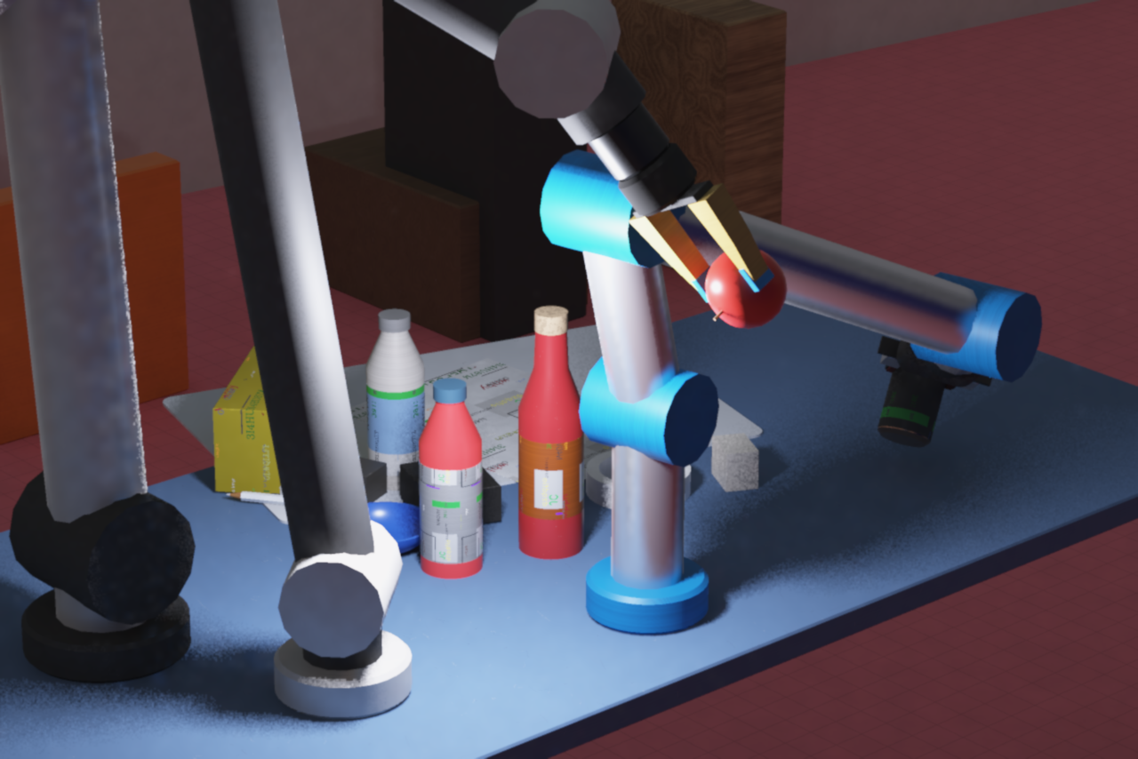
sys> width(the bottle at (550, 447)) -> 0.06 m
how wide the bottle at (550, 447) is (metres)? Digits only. 0.06
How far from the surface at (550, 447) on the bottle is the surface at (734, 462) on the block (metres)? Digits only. 0.26
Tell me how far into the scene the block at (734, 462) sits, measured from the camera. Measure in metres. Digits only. 3.34
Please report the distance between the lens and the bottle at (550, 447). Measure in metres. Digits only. 3.16
